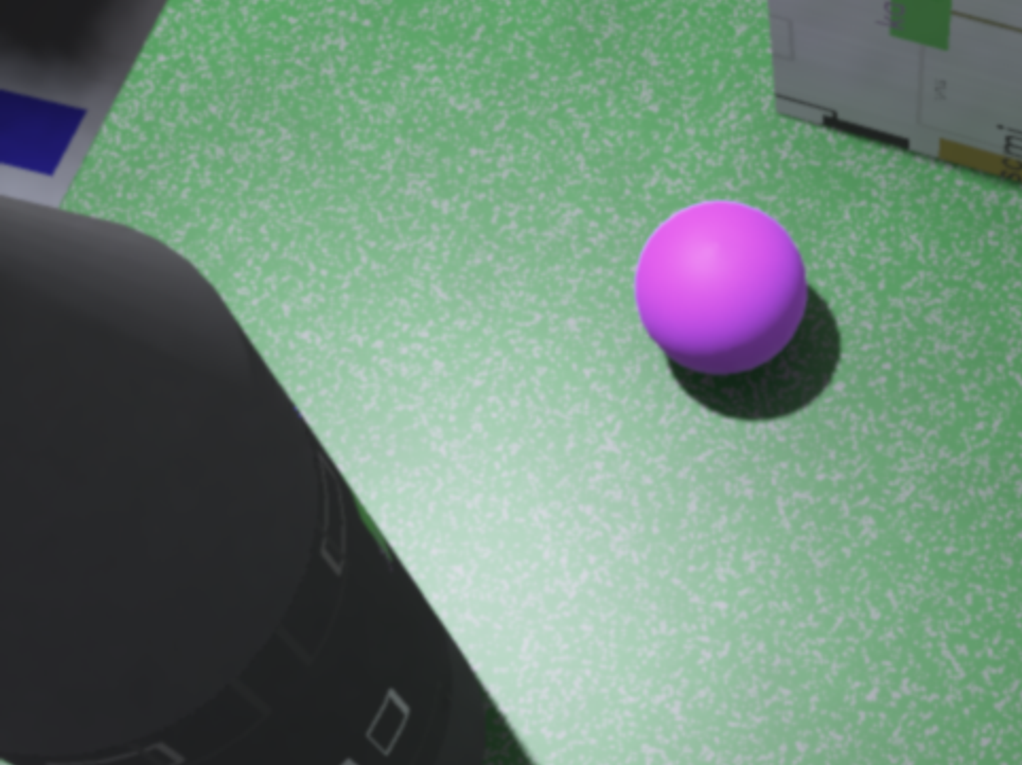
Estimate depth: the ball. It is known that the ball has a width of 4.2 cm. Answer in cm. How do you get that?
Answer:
Actual span ~ 4.2 cm (your figure)
Endpoints: (660, 348), (781, 227)
Apparent span = sqrt((781 - 660)**2 + (348 - 227)**2) = 171 px
Focal length ~ 1830 px
Depth = focal length * actual span / apparent span = 1830 * 4.2 / 171 = 44.9 cm
